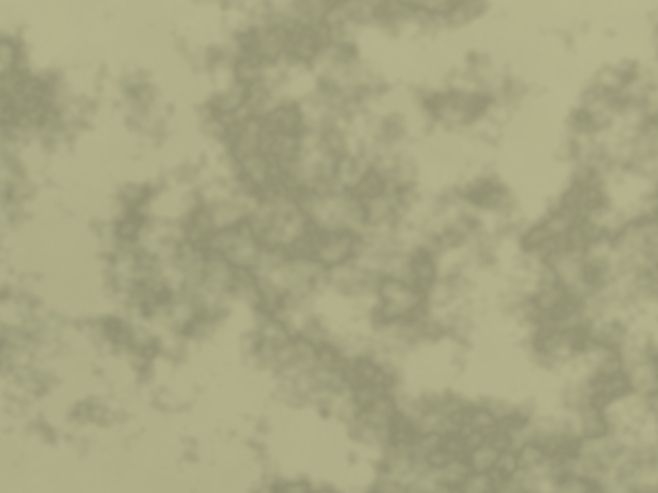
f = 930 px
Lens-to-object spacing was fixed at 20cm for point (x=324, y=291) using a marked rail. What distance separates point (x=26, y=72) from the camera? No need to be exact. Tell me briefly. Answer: 19cm.
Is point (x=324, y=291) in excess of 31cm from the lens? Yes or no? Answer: No
